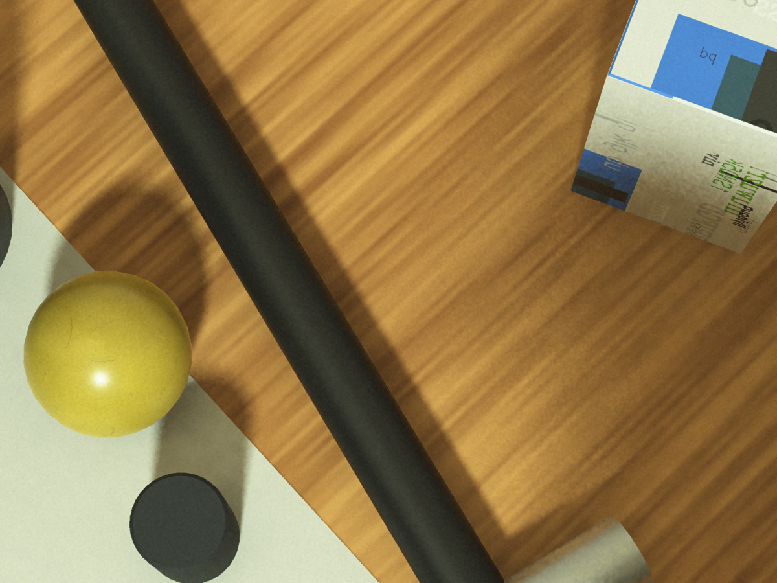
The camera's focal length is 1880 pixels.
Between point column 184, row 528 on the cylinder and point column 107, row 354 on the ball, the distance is 62 mm.
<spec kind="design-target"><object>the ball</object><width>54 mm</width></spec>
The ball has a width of 56 mm.
